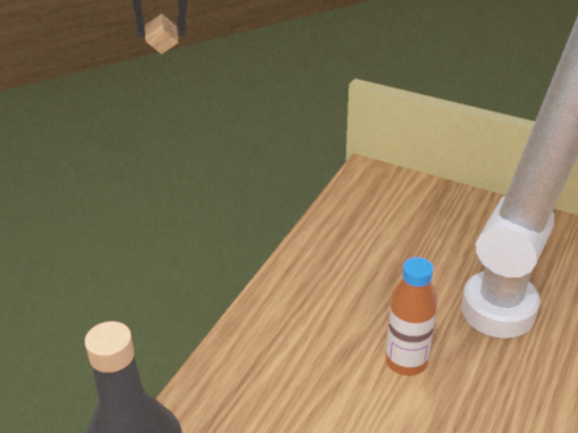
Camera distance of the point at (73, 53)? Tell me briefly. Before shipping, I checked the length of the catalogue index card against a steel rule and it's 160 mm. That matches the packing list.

3000 mm or so.

